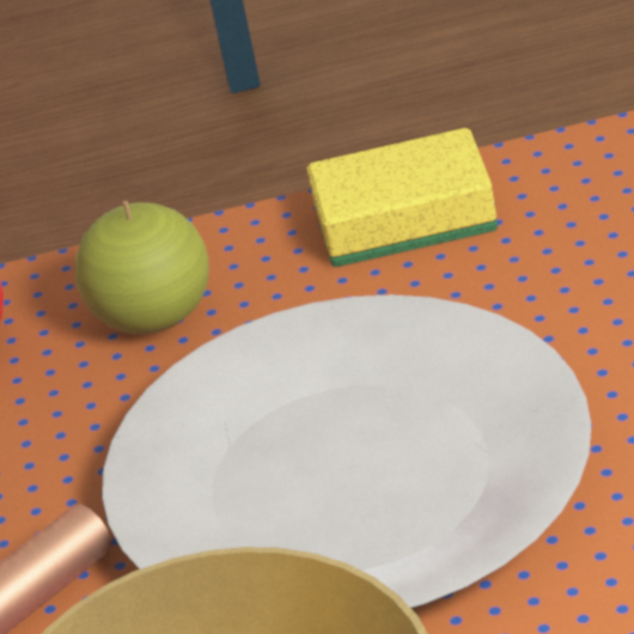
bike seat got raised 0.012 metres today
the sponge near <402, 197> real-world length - 0.09 metres
